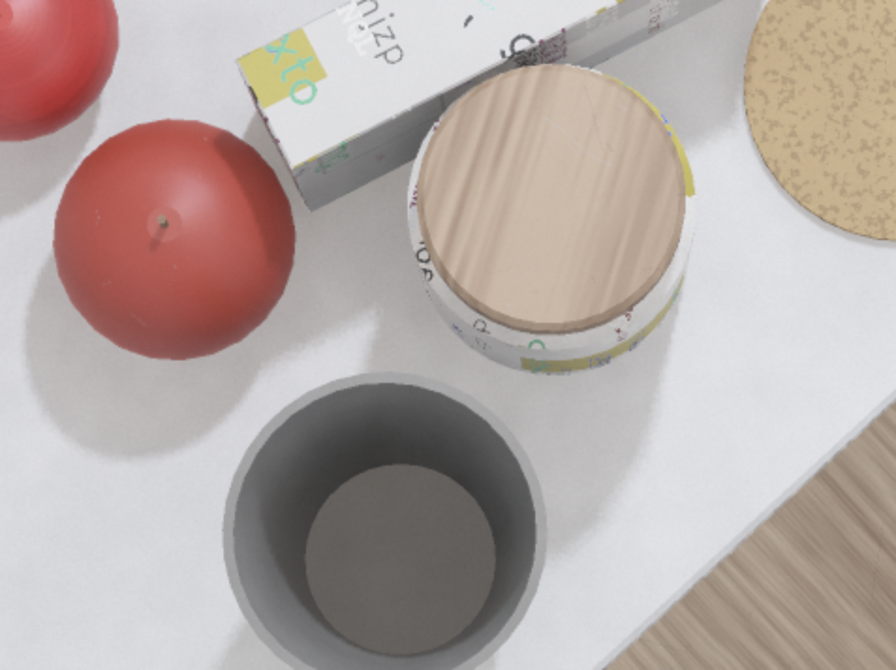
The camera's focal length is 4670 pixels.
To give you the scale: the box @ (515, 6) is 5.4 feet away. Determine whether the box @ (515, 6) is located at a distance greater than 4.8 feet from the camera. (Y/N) Y.
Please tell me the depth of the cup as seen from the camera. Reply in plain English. The cup has a depth from the camera of 5.7 feet.
